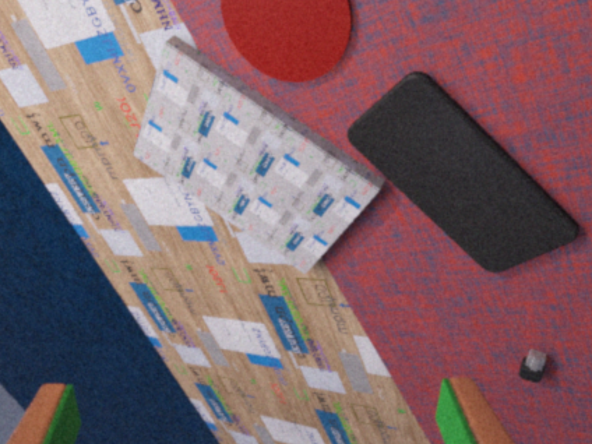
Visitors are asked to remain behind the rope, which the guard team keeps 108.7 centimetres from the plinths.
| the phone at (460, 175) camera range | 37.9 centimetres. |
